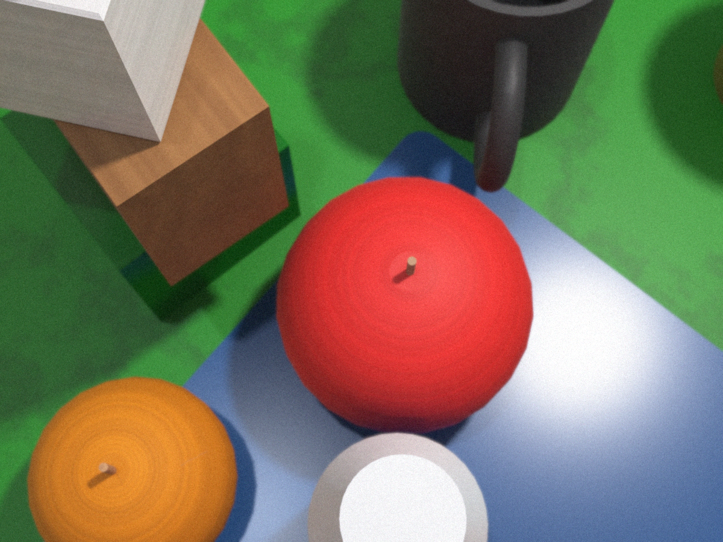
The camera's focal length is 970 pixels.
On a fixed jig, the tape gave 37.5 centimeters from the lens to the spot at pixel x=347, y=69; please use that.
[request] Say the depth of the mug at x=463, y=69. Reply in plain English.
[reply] That's 31.8 centimeters.
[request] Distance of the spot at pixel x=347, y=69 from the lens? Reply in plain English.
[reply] 37.5 centimeters, as you mentioned.
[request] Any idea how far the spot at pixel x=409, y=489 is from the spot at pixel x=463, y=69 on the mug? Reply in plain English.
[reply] I get 14.9 centimeters.
